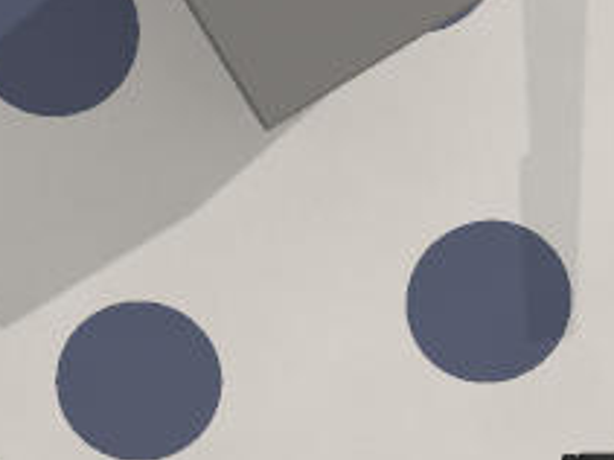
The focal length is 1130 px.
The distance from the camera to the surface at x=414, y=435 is 0.162 m.
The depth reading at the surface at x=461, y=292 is 0.159 m.
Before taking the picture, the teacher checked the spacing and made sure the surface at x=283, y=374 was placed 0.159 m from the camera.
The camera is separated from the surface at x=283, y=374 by 0.159 m.
